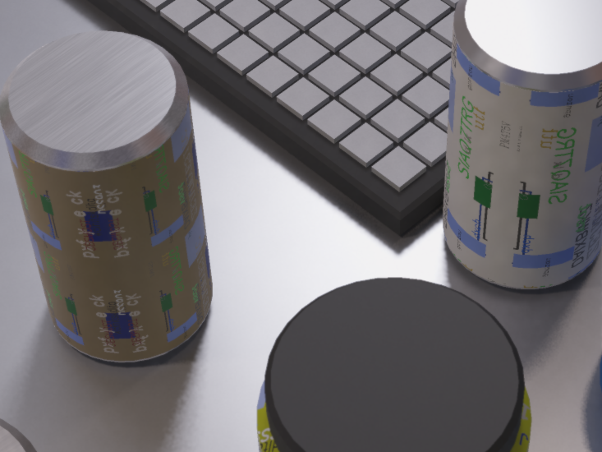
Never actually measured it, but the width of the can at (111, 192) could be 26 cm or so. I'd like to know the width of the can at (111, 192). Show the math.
Distance from the camera: about 60.4 cm
Opposite edges: (25, 218), (199, 174)
Apparent span = sqrt((199 - 25)^2 + (218 - 174)^2) = 179 px
Focal length: about 1680 px
Real span = distance from the camera * apparent span / focal length = 60.4 * 179 / 1680 = 6.4 cm
